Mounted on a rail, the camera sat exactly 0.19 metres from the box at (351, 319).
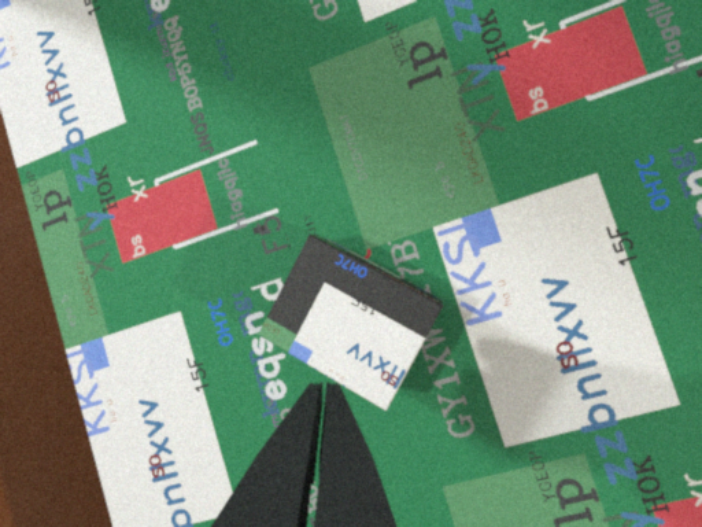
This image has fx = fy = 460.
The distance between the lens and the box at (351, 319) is 0.19 metres.
